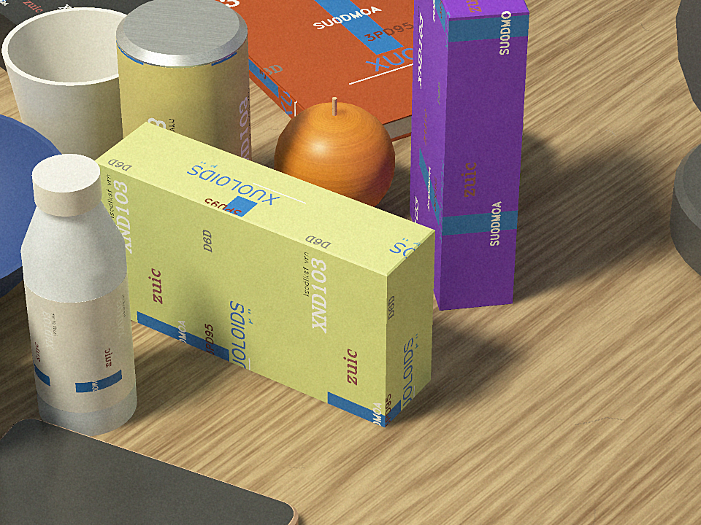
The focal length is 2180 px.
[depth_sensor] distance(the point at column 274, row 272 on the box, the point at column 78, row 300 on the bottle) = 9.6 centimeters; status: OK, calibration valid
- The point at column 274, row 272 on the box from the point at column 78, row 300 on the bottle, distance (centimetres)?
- It's 9.6 centimeters, as stated.
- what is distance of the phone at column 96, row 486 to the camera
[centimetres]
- The camera is 99.4 centimeters from the phone at column 96, row 486.
